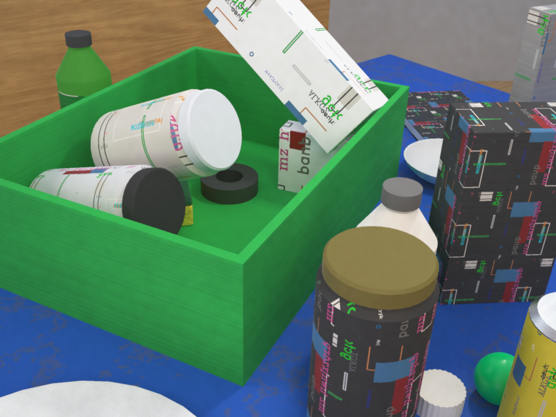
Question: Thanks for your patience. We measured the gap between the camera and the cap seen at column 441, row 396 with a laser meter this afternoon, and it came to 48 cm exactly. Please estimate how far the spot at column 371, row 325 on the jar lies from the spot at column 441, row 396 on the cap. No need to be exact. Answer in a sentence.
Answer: I get 14 cm.

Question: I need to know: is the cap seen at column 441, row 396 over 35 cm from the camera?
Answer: yes

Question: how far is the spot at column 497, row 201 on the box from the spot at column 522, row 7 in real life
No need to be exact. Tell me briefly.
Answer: Straight line: 338 cm.

